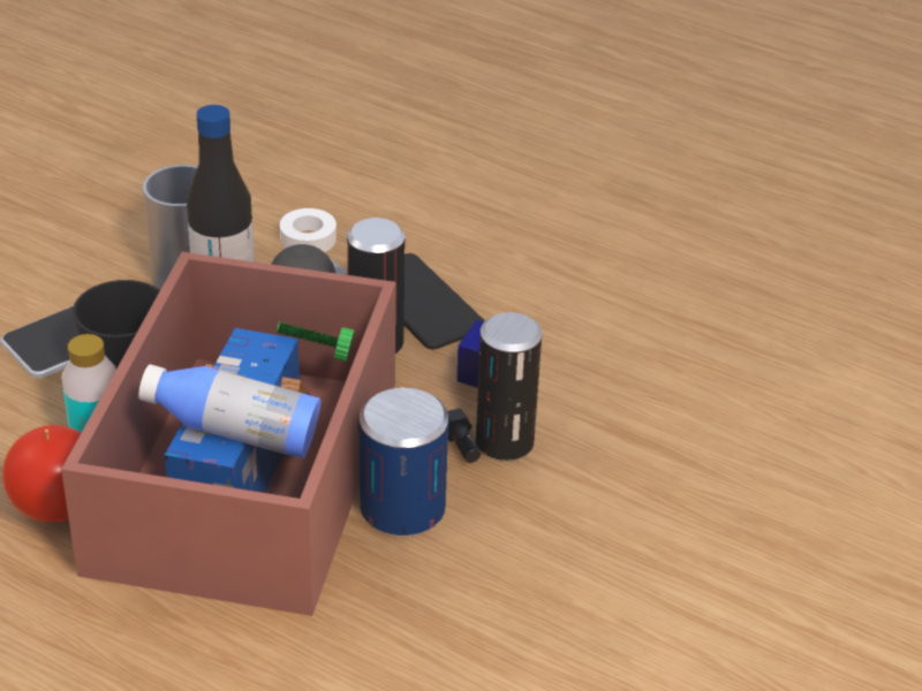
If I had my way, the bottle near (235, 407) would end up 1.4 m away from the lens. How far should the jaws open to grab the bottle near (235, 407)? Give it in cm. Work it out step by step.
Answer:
Distance ≈ 144.6 cm
Opposite edges: (220, 434), (236, 375)
Apparent size = √((236 - 220)² + (434 - 375)²) = 61 px
Focal length ≈ 1780 px
Actual size = distance × apparent size / focal length = 144.6 × 61 / 1780 = 5.0 cm
